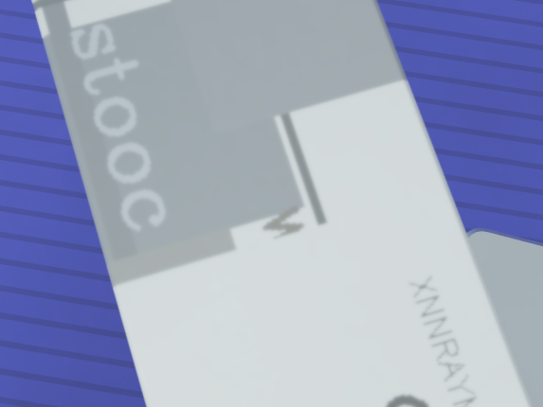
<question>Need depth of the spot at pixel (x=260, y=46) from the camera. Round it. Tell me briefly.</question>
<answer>17 cm or so.</answer>
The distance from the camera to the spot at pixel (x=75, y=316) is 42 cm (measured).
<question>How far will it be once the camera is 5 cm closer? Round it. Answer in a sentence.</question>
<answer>That would be 37 cm.</answer>
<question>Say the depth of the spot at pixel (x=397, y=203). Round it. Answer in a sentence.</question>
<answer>It's 16 cm away.</answer>
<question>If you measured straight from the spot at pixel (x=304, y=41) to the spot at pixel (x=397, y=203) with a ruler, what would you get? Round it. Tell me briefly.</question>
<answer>Straight line: 3 cm.</answer>
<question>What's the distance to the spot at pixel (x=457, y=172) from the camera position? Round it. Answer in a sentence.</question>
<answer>The camera is 44 cm from the spot at pixel (x=457, y=172).</answer>
